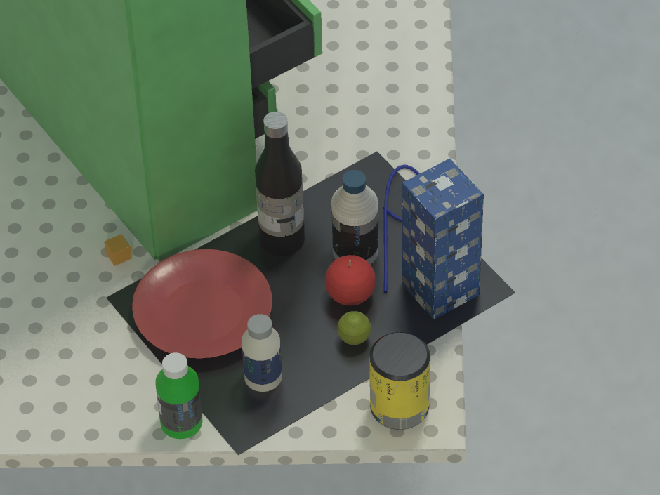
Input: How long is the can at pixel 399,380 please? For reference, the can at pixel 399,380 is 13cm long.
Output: 13cm
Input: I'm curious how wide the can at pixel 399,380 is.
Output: 7cm
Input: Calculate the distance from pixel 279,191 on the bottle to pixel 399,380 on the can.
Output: 33cm
